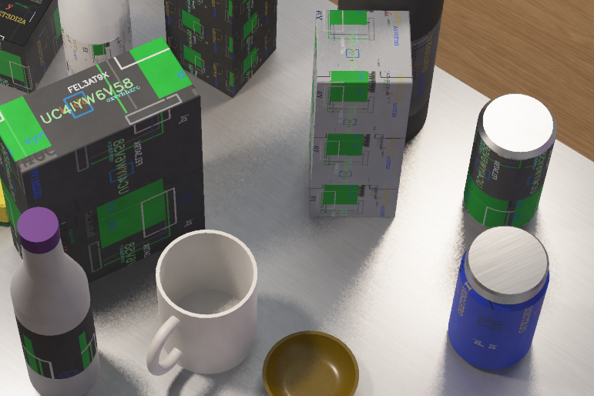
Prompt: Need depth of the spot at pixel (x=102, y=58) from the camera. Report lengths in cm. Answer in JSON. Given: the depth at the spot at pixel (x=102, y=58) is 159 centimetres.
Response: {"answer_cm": 159}

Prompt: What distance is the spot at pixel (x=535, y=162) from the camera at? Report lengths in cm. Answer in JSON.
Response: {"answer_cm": 153}

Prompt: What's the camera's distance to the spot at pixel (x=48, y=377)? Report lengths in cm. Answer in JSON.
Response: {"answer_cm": 149}

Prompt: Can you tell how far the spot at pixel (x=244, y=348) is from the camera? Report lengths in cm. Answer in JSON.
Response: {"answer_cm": 153}

